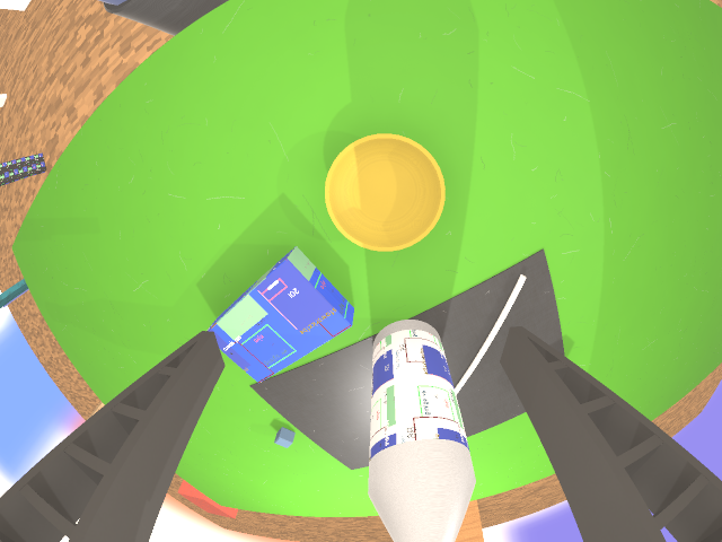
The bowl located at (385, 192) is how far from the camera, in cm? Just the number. 19.9
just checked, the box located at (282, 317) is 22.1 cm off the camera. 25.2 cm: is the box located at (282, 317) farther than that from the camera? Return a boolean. false
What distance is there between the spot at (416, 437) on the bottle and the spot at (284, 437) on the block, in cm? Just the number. 25.2
